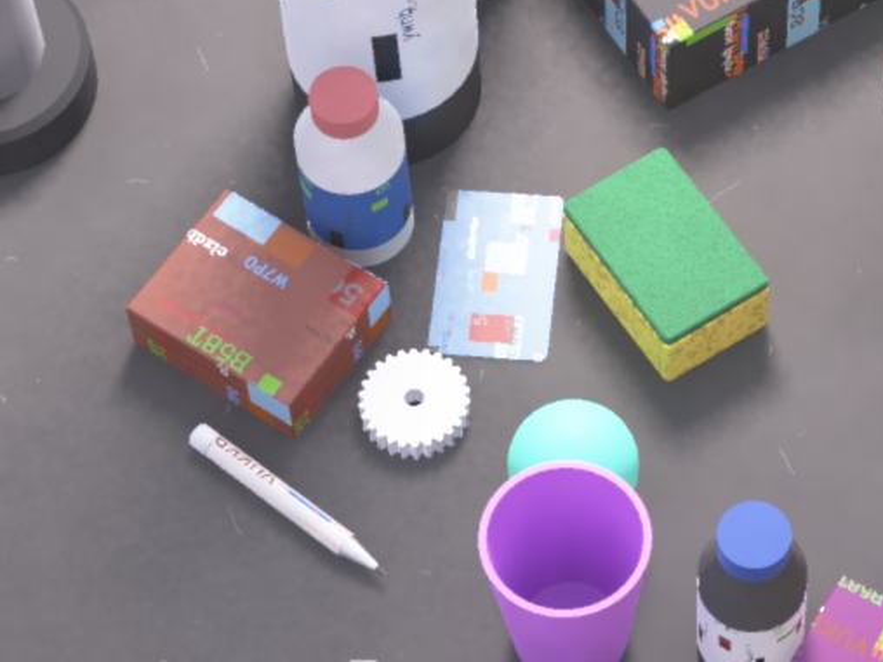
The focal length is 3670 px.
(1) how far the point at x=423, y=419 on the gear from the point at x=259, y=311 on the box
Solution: 0.09 metres
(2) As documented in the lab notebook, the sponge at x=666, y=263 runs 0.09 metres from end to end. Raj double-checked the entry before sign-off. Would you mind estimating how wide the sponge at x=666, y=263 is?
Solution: 0.06 metres
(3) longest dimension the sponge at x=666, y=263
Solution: 0.09 metres
